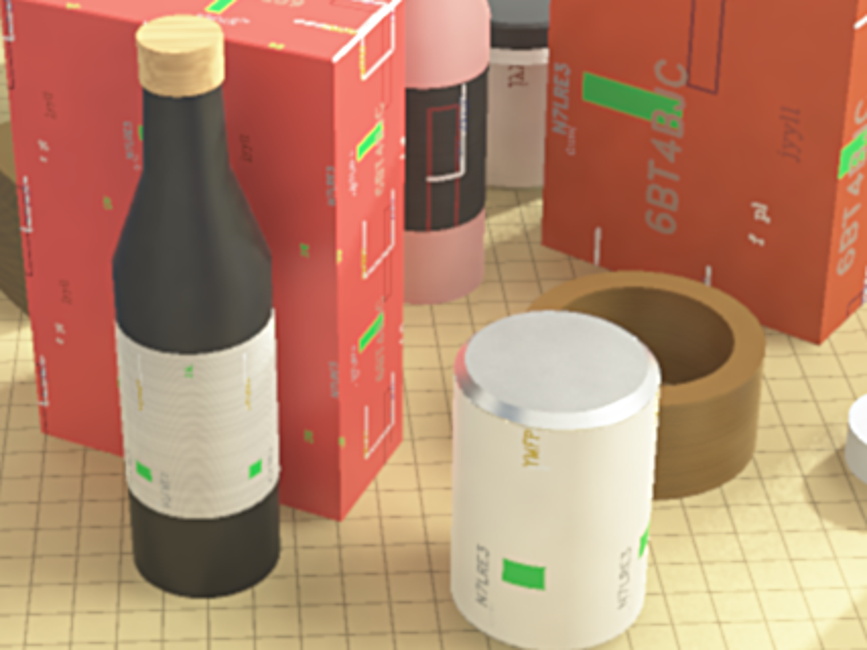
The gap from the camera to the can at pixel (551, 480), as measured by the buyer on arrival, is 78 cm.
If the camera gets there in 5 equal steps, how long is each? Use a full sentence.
That would be 15.6 cm.
